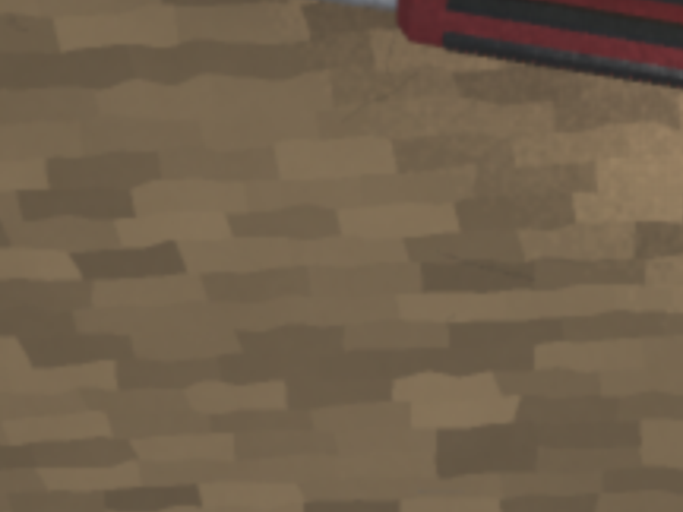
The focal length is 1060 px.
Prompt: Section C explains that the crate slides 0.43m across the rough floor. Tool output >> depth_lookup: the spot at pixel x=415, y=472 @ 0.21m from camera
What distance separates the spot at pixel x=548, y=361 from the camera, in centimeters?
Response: 19.2 centimetres.

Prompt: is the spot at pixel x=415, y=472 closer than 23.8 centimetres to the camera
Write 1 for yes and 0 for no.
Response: 1

